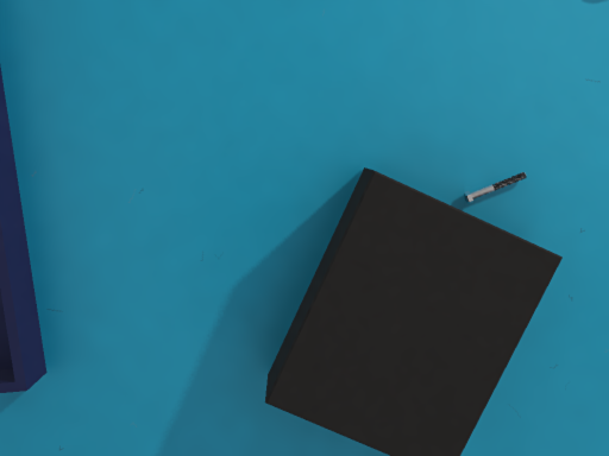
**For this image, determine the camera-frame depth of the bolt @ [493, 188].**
24.8 cm

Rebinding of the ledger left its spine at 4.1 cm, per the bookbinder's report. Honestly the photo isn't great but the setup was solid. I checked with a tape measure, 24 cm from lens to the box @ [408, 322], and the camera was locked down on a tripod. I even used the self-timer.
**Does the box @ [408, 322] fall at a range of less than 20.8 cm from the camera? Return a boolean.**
False

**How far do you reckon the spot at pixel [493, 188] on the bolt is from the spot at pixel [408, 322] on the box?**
7.1 cm

